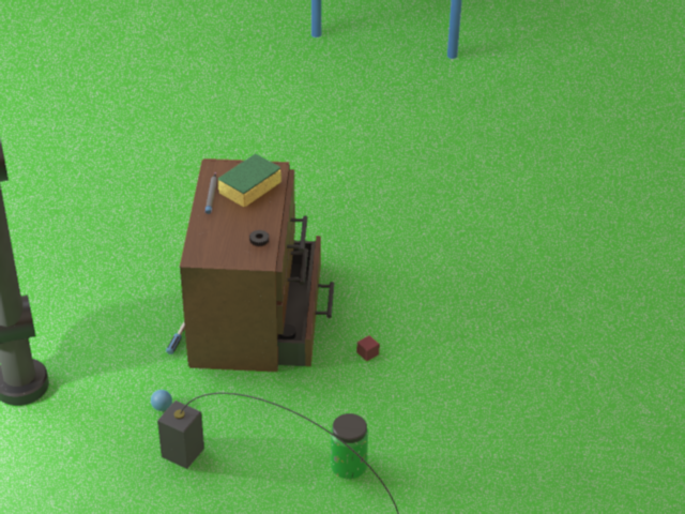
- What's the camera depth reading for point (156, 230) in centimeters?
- 319 cm.
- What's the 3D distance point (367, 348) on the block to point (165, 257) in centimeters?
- 55 cm.
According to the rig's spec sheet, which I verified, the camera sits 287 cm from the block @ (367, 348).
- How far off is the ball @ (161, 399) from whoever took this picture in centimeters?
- 275 cm.
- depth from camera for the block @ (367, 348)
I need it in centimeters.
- 287 cm.
